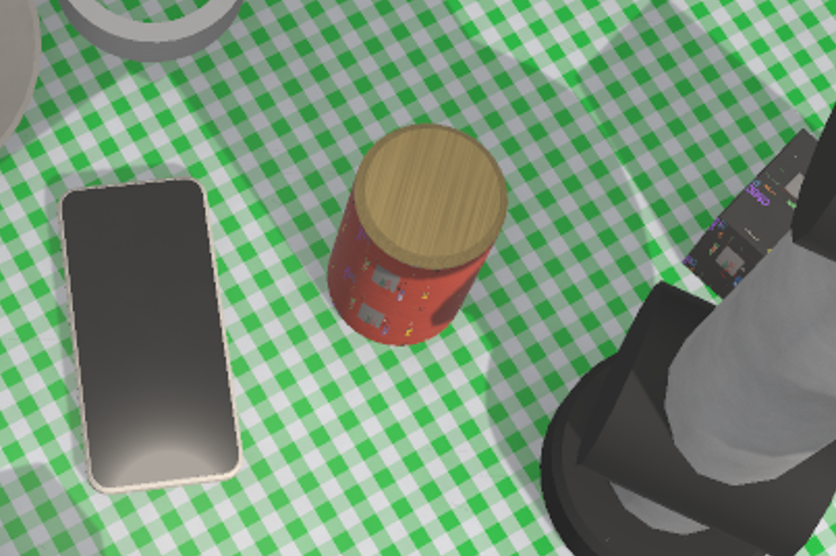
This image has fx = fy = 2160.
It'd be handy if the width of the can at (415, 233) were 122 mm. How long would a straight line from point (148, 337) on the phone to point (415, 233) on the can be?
158 mm.
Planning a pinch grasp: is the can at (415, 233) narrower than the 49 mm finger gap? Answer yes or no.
No.
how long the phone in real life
146 mm.
